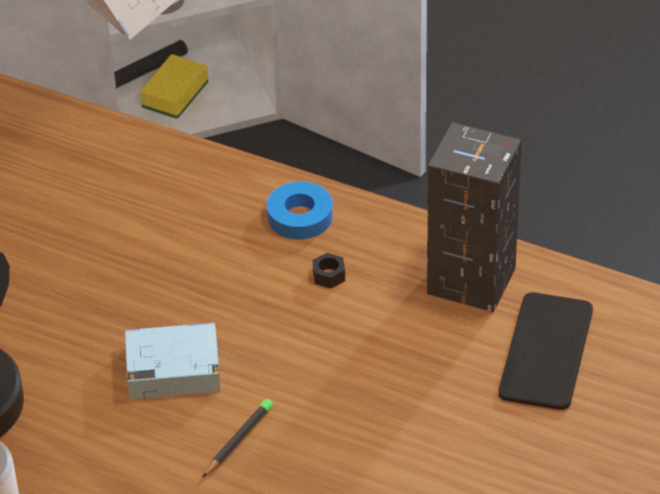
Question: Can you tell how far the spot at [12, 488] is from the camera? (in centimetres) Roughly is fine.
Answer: Roughly 213 centimeters.

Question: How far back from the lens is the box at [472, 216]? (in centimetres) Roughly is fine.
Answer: Roughly 232 centimeters.

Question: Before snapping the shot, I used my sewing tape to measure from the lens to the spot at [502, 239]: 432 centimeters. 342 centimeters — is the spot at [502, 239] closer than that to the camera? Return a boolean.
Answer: False

